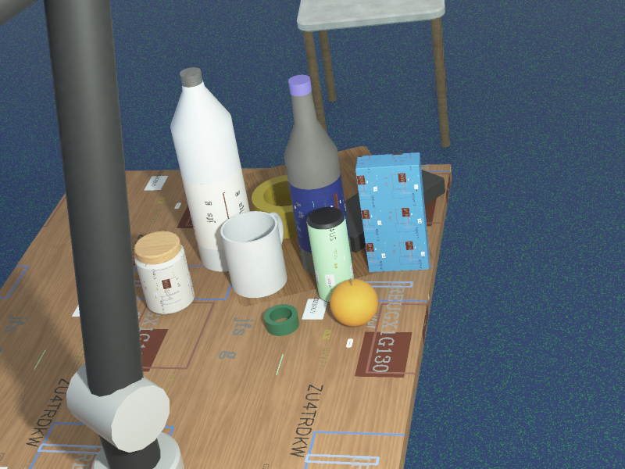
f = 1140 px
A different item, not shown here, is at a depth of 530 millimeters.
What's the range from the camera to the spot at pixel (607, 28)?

I'd say 4120 millimeters.

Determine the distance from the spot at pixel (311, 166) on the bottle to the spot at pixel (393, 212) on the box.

Somewhere around 135 millimeters.

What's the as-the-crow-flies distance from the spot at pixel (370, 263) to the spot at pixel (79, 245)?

Around 571 millimeters, point to point.

